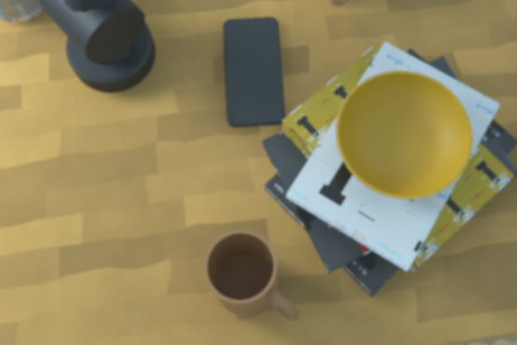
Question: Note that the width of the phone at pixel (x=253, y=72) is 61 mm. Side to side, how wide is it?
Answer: 61 mm

